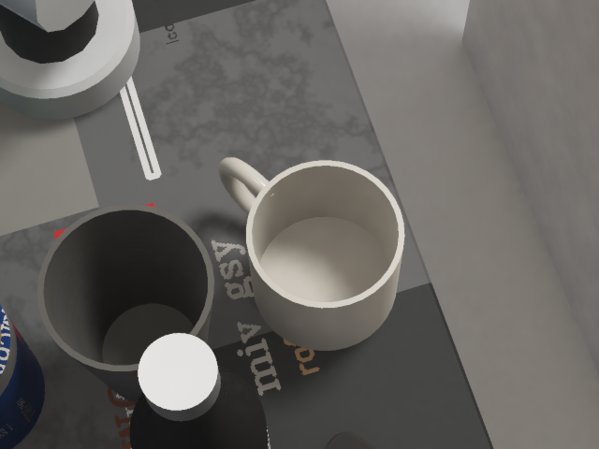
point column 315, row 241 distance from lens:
78.7 cm
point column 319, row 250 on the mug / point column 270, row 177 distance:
5.5 cm
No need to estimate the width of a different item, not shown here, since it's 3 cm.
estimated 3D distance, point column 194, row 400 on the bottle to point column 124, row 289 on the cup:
24 cm
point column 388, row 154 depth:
166.1 cm
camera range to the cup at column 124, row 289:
75.3 cm
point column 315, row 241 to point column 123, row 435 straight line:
15.1 cm
